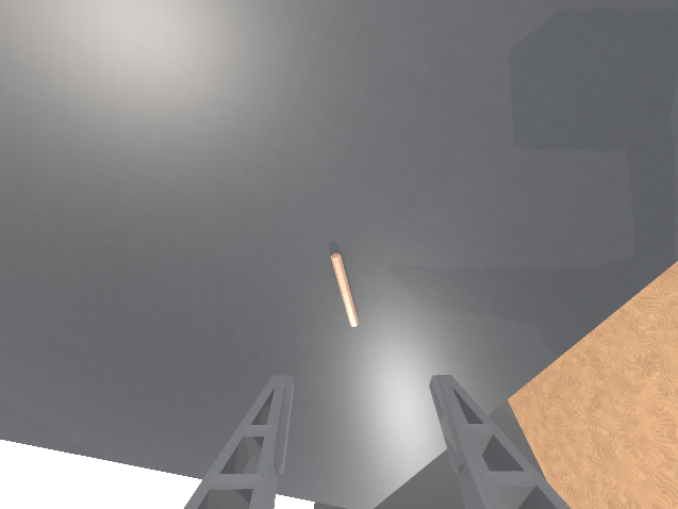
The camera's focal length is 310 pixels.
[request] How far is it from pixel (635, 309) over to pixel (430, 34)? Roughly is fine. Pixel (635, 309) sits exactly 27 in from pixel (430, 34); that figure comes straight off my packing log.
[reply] 27 in
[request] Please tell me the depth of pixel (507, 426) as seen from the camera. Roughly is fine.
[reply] 81 in
